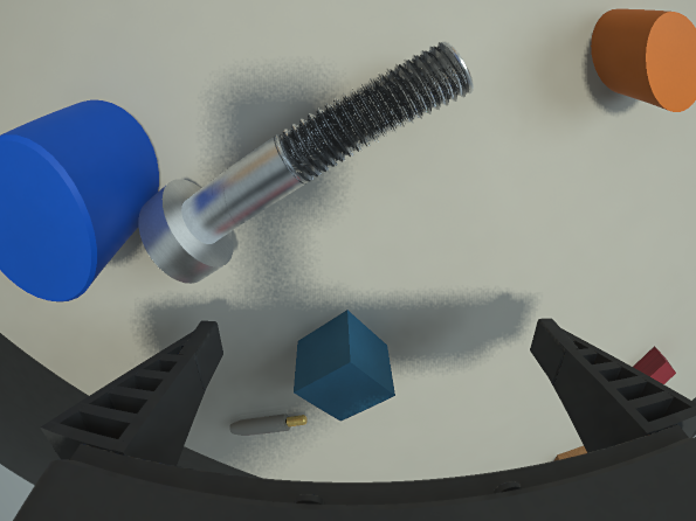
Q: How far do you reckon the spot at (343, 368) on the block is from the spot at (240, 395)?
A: 8.1 cm.
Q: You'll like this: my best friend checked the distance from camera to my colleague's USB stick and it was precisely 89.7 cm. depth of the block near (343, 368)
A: 12.1 cm.
